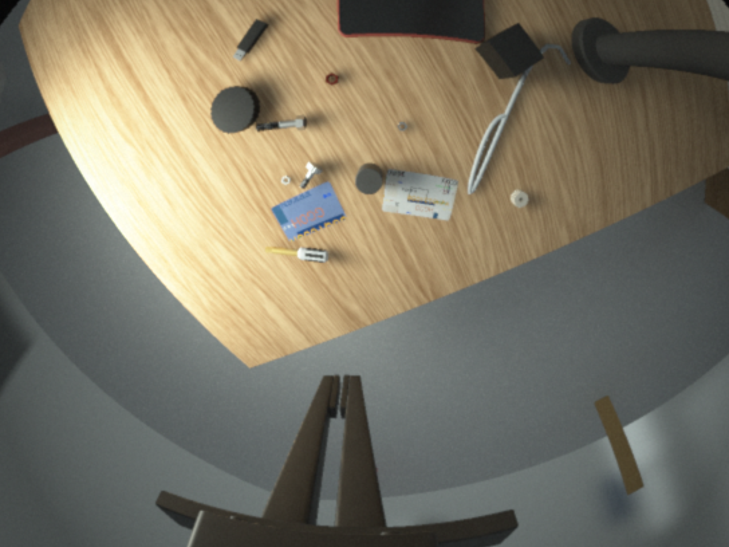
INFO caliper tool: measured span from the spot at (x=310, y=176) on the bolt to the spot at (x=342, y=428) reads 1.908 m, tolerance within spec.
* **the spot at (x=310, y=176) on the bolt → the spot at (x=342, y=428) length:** 1.908 m.
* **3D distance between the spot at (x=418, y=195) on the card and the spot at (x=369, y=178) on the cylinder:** 0.06 m.
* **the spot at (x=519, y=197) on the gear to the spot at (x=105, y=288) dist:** 1.94 m.
